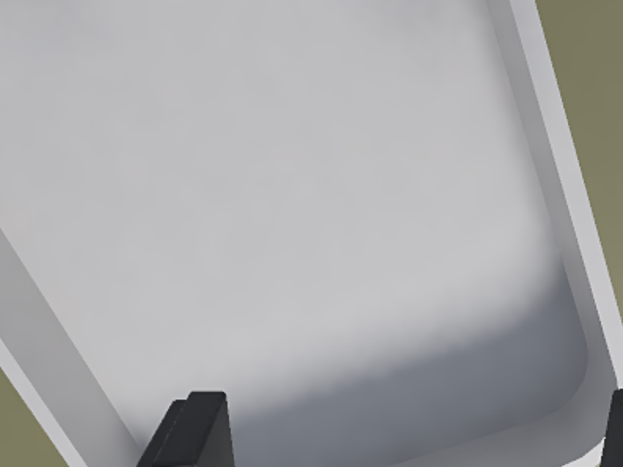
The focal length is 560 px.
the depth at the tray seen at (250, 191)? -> The camera is 17.3 cm from the tray seen at (250, 191).
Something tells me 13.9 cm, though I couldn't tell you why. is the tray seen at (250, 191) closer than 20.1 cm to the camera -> yes
